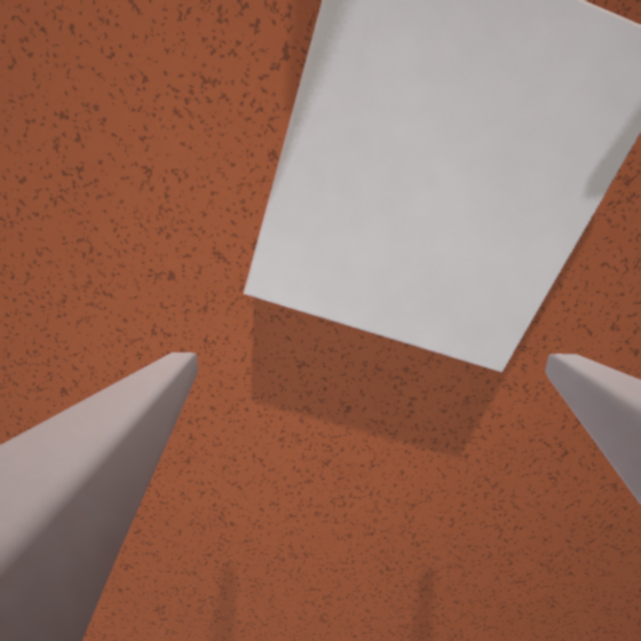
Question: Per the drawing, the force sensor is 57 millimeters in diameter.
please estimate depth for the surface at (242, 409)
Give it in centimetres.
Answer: About 16.7 cm

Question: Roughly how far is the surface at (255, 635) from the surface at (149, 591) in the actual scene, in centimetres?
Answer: About 6.3 cm

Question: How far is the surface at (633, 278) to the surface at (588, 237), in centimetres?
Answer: About 2.4 cm

